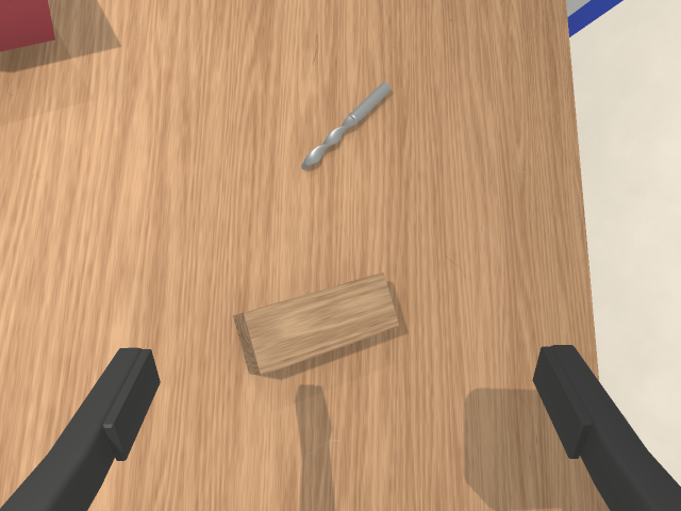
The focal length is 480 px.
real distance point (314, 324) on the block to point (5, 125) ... 6.5 inches.
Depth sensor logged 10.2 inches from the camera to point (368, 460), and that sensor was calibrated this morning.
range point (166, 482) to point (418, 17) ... 12.5 inches.
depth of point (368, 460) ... 10.2 inches.
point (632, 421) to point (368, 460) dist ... 12.5 inches.
